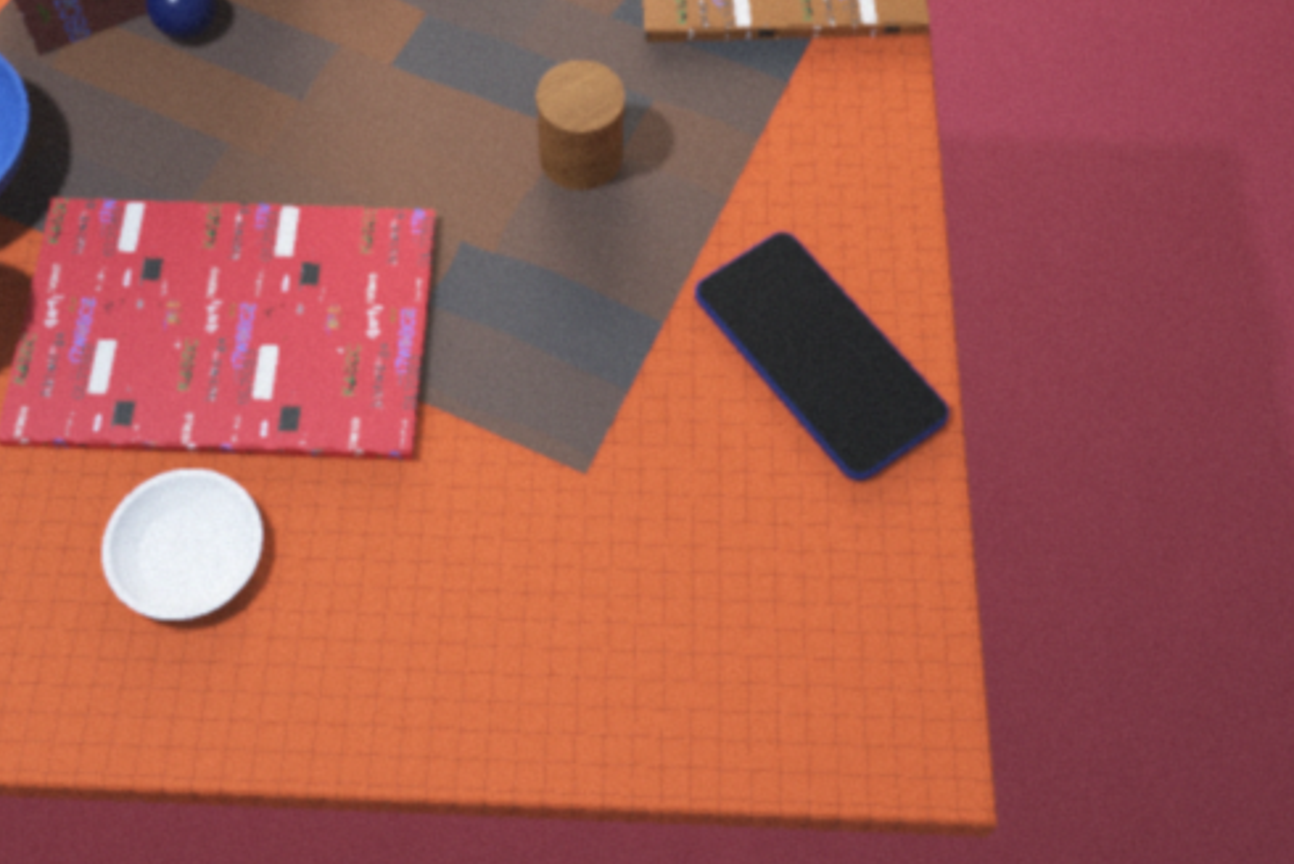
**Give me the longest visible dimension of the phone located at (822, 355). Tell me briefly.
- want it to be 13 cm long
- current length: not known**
About 15 cm, I think.

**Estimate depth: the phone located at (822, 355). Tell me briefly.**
About 94 cm from the camera.

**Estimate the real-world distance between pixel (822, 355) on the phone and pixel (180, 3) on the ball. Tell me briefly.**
Estimated: 44 cm.

